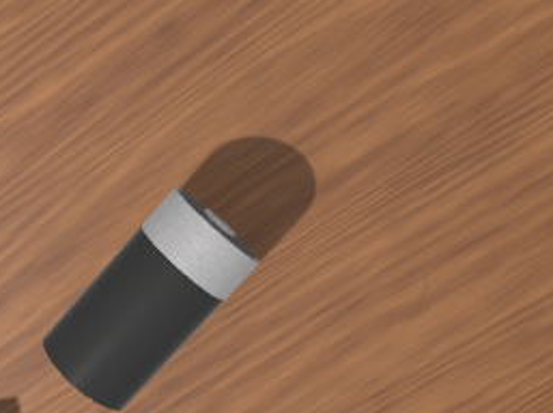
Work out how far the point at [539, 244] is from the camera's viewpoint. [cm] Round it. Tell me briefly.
It's roughly 27 centimeters from the lens.
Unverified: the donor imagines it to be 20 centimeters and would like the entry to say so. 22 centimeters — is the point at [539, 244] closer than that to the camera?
Nope
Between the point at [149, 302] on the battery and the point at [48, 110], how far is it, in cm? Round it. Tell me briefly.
Roughly 7 centimeters in a straight line.
